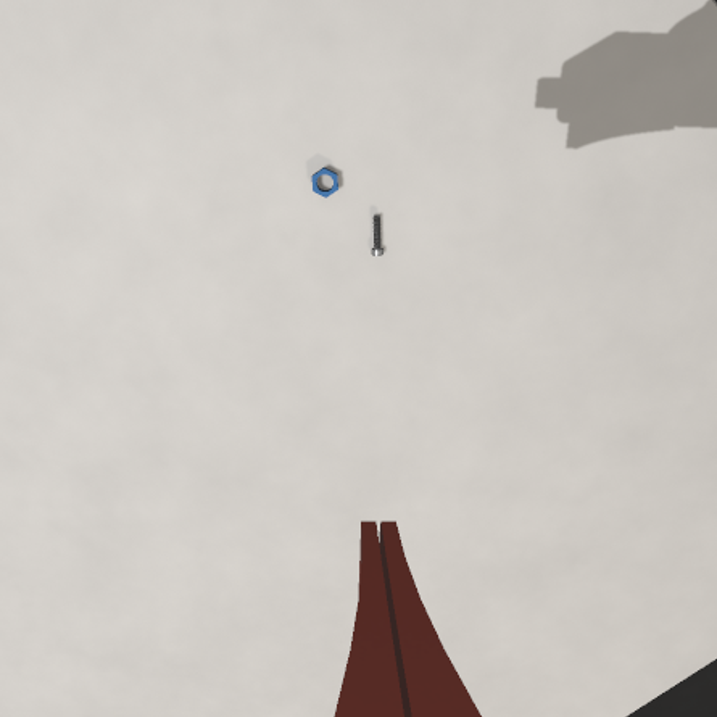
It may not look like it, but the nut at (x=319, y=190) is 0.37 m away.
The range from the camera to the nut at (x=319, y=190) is 0.37 m.
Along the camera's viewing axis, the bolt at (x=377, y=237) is 0.39 m out.
